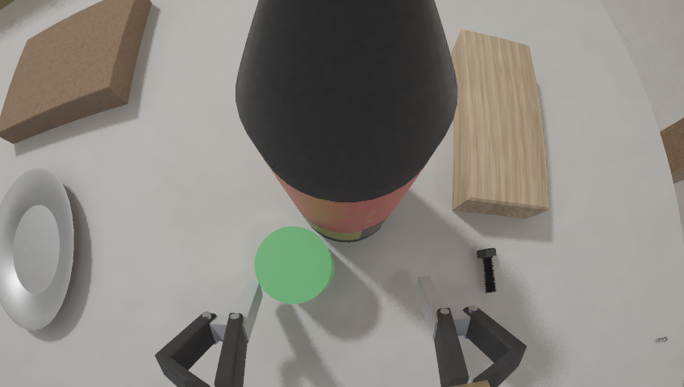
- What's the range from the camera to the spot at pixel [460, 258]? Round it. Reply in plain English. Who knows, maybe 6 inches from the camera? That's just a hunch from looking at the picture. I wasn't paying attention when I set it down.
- It's about 8 inches away.
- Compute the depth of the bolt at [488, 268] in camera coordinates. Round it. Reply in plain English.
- Estimated at 8 inches.
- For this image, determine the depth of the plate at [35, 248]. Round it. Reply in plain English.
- 8 inches from the camera.
